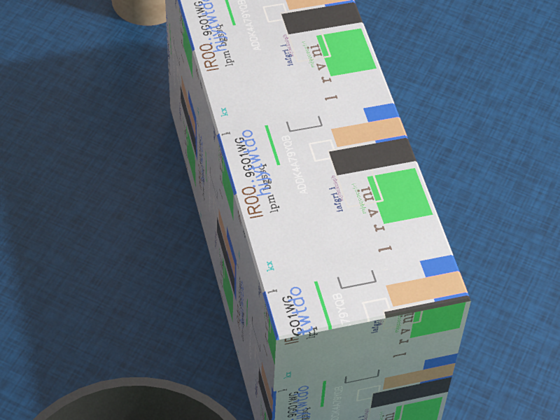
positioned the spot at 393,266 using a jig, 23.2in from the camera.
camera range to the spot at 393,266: 23.2in.
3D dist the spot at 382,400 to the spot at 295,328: 3.2in.
